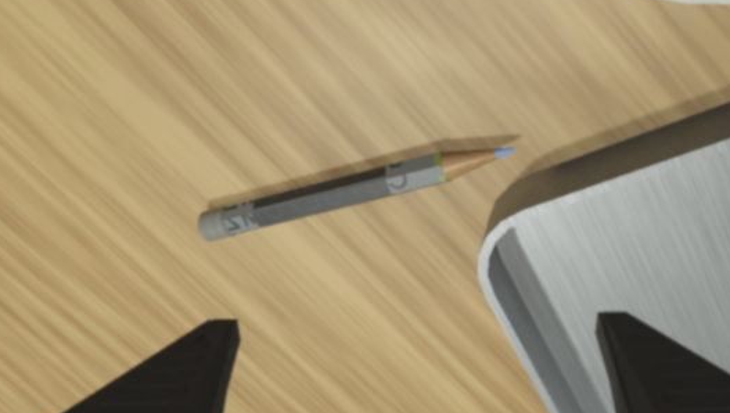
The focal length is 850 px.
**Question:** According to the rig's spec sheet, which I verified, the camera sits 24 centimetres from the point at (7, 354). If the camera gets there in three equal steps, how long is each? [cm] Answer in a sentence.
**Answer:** It works out to 8 centimetres.

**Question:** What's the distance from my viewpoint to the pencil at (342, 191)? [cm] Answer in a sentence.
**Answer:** That's 18 centimetres.

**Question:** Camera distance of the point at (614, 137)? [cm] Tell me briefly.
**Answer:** 16.5 centimetres.

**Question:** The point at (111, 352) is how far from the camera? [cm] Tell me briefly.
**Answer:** Depth: 23 centimetres.

